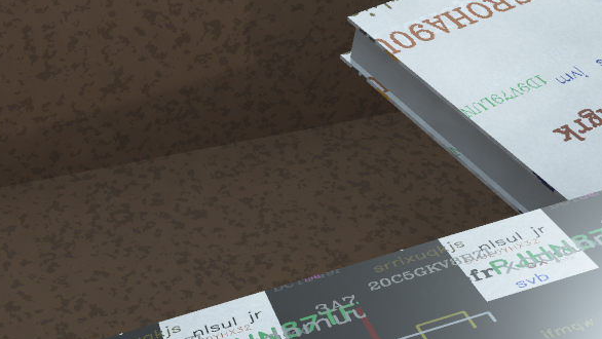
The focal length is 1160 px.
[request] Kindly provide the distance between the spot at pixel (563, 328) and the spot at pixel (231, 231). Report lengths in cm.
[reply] 16.2 centimetres.
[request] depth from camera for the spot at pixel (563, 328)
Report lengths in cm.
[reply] 18.7 centimetres.
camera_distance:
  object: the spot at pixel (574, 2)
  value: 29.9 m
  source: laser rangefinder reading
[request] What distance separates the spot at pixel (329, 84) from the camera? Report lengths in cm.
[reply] 36.8 centimetres.
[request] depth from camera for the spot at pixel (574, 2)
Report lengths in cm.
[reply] It looks closer to 29.9 centimetres, so I'd double-check that 29.9 m.
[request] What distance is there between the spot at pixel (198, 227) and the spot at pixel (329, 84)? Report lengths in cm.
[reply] 6.6 centimetres.
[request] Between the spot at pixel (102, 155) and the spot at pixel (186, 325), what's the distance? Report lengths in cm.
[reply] 15.6 centimetres.
